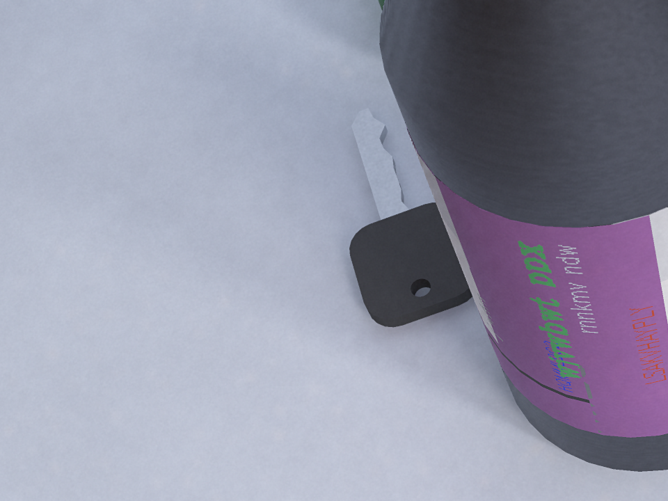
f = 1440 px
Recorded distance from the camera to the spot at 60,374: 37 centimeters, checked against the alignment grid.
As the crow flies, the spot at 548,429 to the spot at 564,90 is 12 centimeters.
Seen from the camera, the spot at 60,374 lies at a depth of 37 centimeters.
